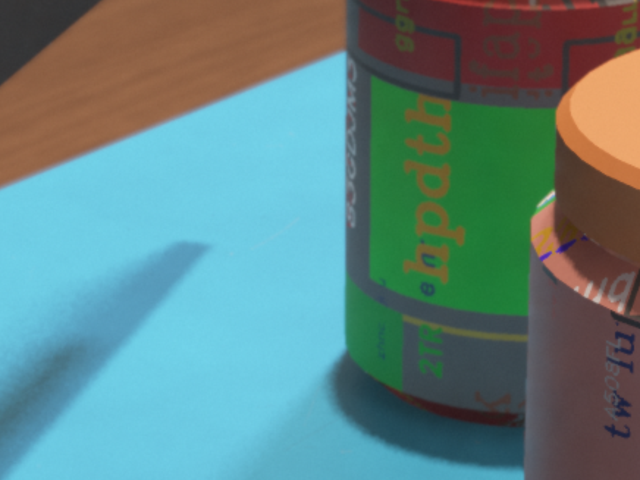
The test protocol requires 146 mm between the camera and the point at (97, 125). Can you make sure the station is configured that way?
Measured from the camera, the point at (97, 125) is 3007 mm away.
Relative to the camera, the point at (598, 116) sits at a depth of 473 mm.
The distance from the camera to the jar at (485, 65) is 604 mm.
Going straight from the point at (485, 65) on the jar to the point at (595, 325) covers 149 mm.
